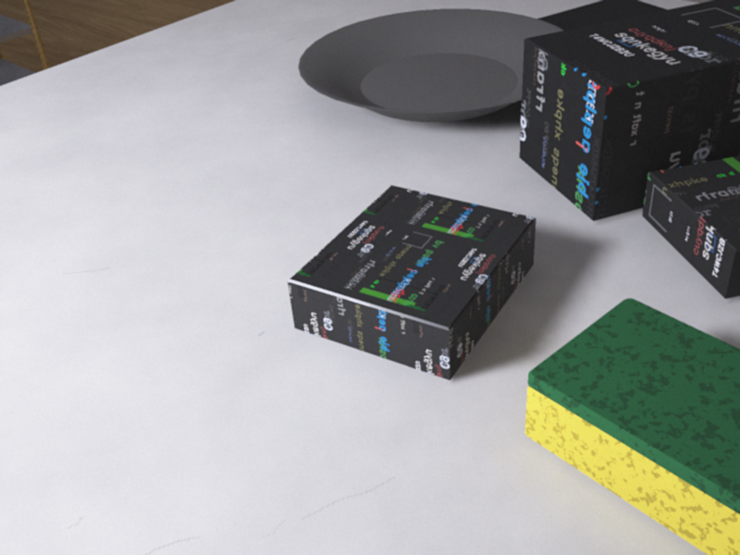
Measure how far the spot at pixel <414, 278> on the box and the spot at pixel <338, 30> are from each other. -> about 12.9 in
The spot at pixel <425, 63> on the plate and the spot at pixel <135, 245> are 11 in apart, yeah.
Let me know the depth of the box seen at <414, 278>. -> about 13.8 in
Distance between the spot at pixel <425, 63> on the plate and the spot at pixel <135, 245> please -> 11 in
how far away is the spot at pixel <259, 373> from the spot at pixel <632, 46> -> about 10 in
